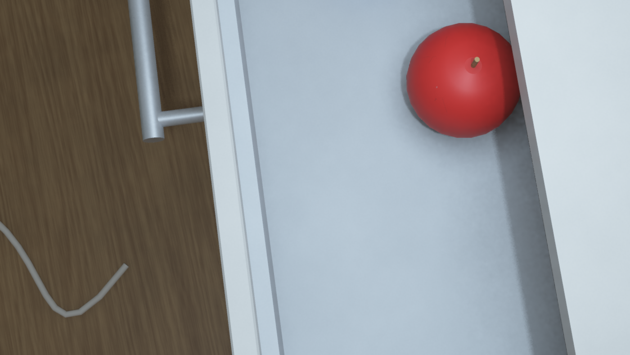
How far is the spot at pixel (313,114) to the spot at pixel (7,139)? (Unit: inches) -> 16.9in
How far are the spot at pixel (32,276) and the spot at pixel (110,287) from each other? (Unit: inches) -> 2.7in
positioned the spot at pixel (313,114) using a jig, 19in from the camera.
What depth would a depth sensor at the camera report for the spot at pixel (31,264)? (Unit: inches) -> 30.6in
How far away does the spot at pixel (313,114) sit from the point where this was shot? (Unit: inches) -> 19in
